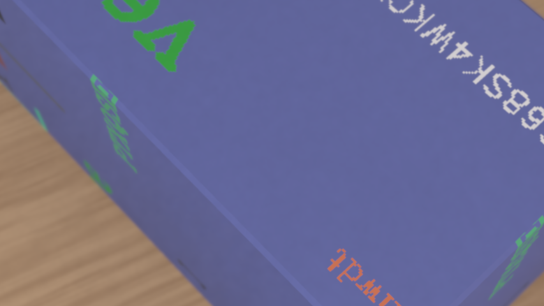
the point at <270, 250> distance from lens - 164 mm
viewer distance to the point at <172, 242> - 222 mm
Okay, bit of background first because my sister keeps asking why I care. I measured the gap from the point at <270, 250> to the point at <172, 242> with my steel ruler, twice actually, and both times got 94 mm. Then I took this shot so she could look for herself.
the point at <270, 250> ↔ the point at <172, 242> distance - 94 mm
